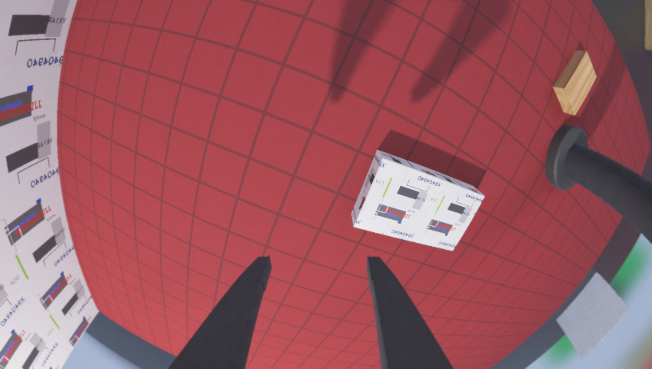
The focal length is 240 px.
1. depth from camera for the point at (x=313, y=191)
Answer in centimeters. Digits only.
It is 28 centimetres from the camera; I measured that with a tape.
28
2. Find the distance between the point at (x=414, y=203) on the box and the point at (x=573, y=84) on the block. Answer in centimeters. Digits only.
29.9
